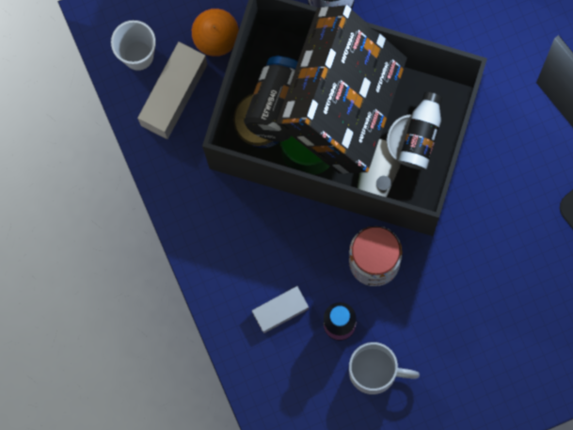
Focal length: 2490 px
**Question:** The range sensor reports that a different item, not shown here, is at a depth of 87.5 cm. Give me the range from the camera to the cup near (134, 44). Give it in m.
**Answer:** 4.08 meters.

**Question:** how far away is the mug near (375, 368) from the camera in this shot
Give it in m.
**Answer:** 4 meters.

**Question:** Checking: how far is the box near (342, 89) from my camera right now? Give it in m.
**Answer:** Close to 3.81 meters.

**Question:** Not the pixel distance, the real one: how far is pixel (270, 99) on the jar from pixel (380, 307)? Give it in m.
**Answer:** Straight line: 0.41 meters.

